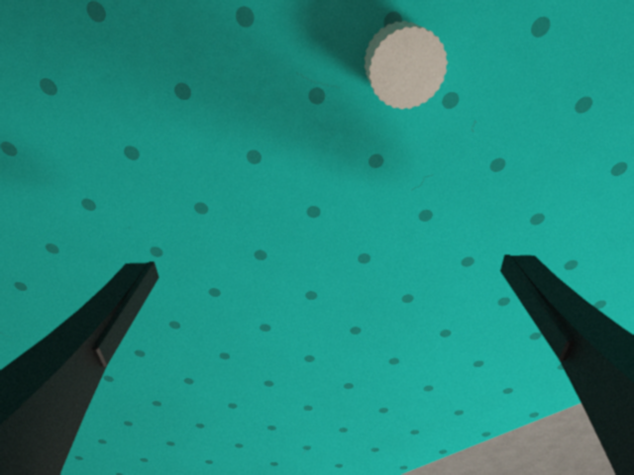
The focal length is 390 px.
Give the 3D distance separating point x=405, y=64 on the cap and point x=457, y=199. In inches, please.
2 inches.
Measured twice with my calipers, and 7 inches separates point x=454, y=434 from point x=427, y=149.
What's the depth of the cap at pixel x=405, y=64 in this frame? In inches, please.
4 inches.
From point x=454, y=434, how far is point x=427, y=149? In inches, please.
7 inches.
